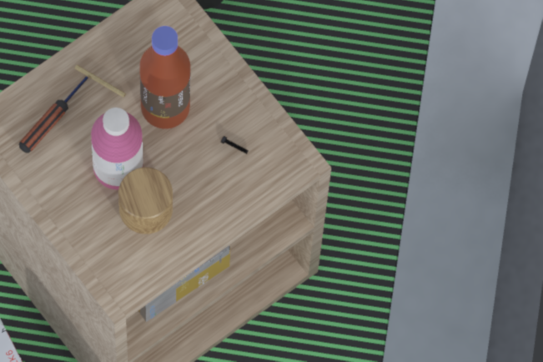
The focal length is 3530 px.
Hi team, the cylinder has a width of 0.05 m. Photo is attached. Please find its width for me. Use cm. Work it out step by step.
True size = 5.0 cm, as given
No estimate is needed, so the answer is 5.0 cm.
